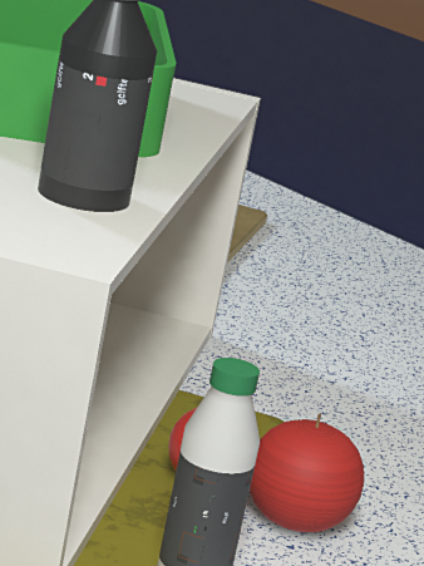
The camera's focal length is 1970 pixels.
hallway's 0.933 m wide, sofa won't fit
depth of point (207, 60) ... 5.836 m
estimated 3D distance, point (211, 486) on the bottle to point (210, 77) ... 4.472 m
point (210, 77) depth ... 5.653 m
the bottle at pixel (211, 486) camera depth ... 1.239 m
